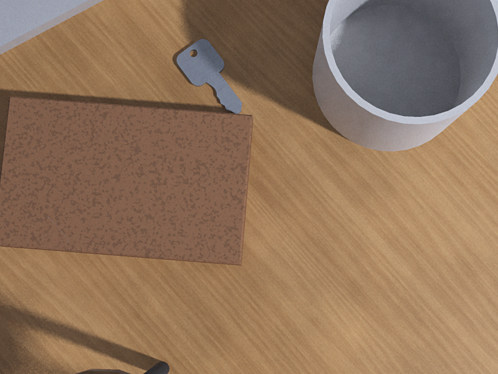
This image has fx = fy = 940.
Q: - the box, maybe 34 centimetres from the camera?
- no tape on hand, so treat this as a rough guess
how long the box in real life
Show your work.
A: Depth ≈ 44.6 cm
Opposite edges: (0, 170), (247, 190)
Apparent size = √((247 − 0)² + (190 − 170)²) = 248 px
Real size = depth × apparent size ÷ focal length = 44.6 × 248 ÷ 940 = 11.8 cm
